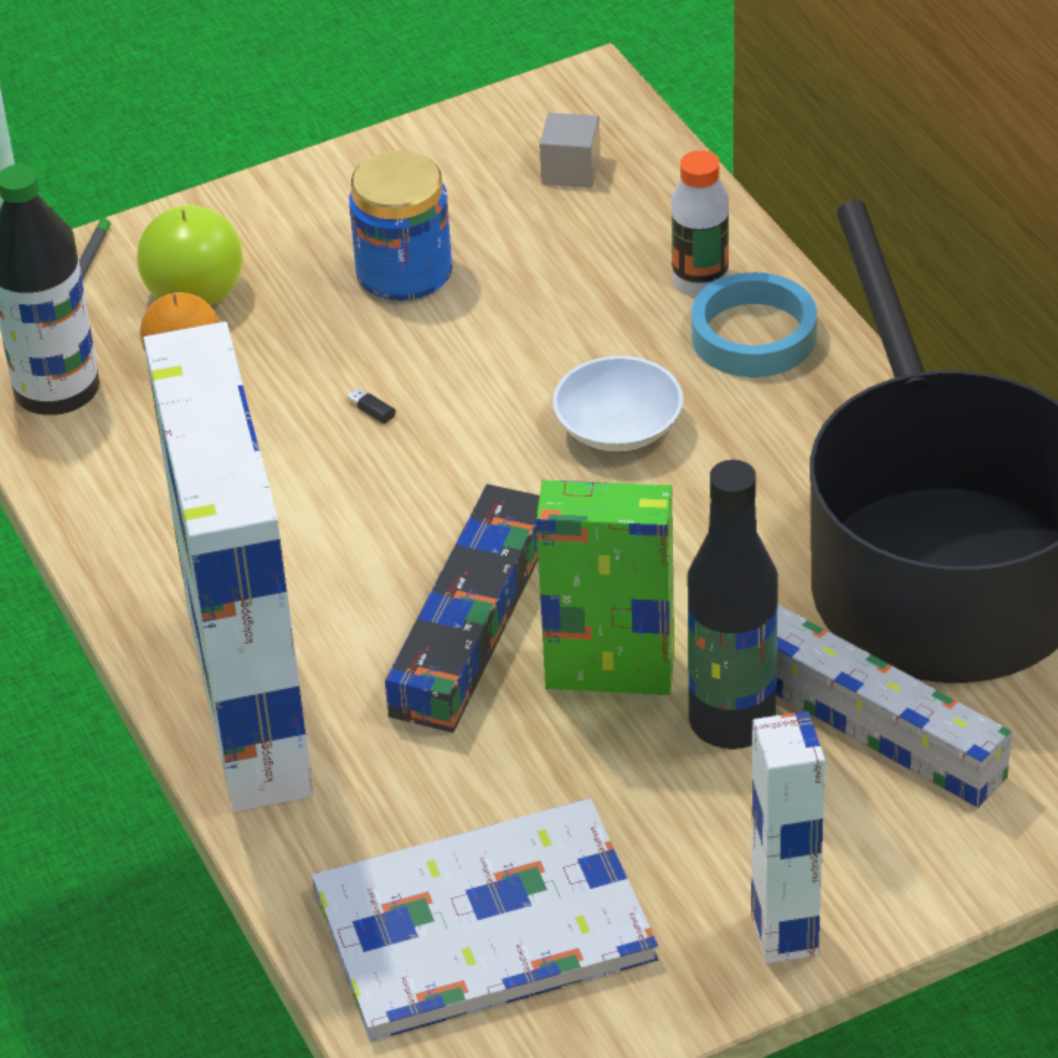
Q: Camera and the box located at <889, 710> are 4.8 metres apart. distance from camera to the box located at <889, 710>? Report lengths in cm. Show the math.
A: Distance ≈ 480.0 cm (your figure)
So the depth is 480.0 cm.
